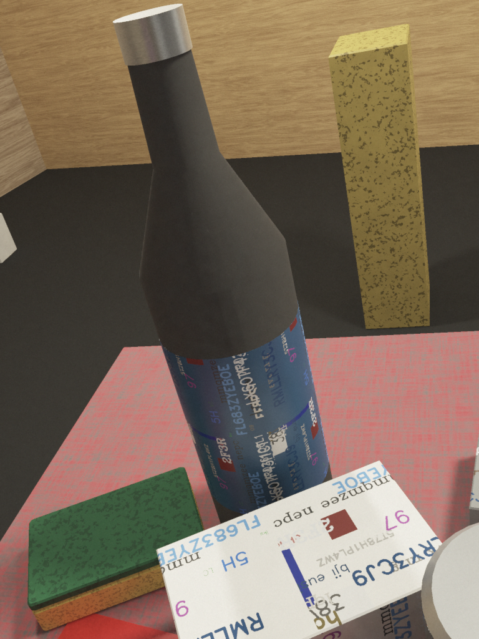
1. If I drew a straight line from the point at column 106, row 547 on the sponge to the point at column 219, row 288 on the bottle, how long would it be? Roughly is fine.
Estimated: 19 centimetres.
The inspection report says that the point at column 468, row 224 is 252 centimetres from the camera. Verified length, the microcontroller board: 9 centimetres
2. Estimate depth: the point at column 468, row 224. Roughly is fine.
252 centimetres.
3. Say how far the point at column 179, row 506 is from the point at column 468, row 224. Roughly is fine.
I get 234 centimetres.
